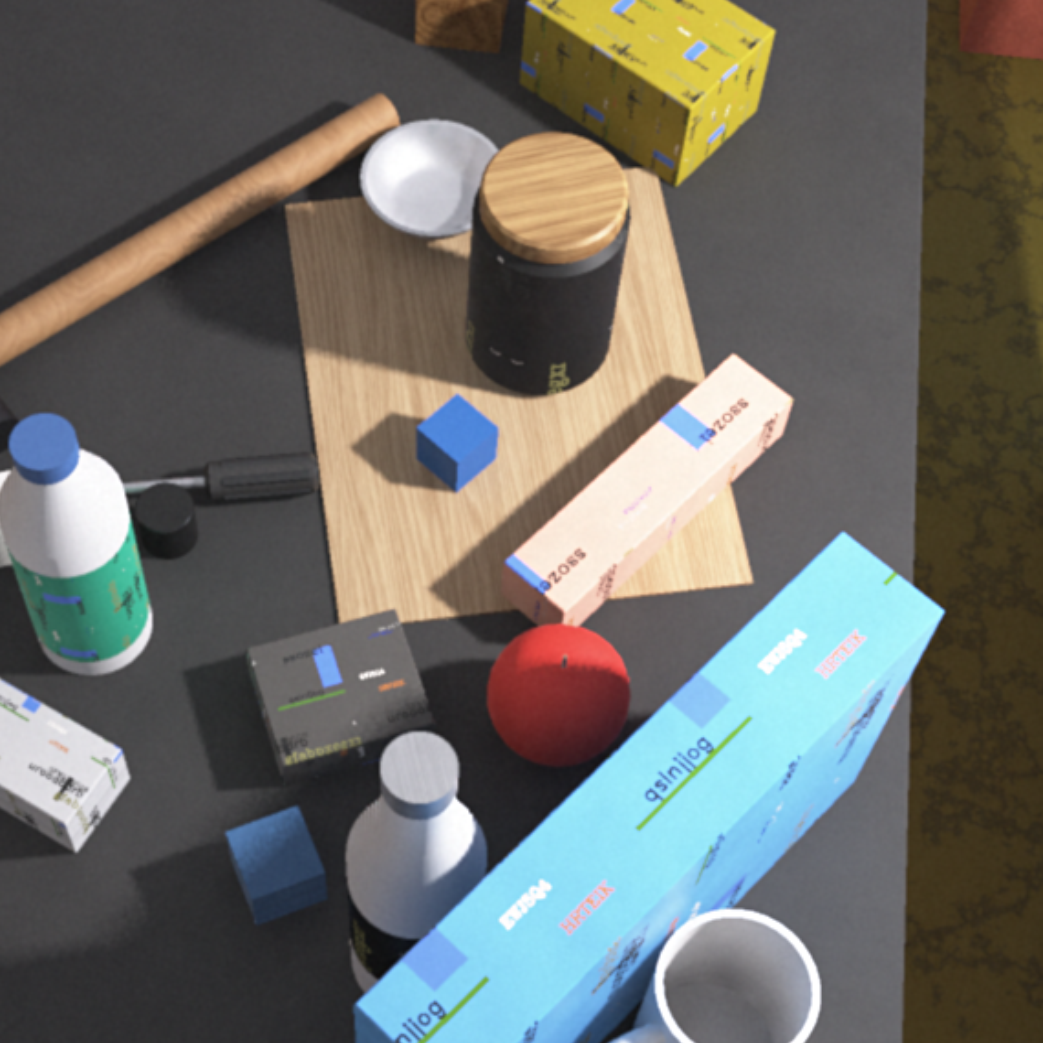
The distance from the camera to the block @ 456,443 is 106.9 cm.
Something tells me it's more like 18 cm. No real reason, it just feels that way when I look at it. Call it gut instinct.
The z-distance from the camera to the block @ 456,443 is 106.9 cm.
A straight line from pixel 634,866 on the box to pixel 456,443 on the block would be 33.8 cm long.
